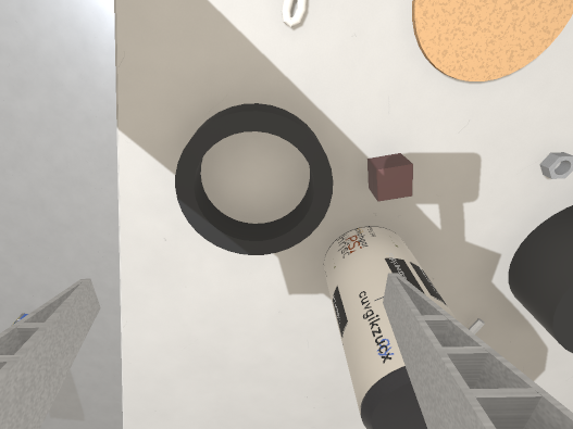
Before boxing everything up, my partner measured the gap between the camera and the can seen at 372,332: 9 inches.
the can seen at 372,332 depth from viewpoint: 9 inches.
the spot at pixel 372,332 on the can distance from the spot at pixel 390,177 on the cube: 5 inches.
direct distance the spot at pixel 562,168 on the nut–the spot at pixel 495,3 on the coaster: 6 inches.
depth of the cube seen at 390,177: 11 inches.
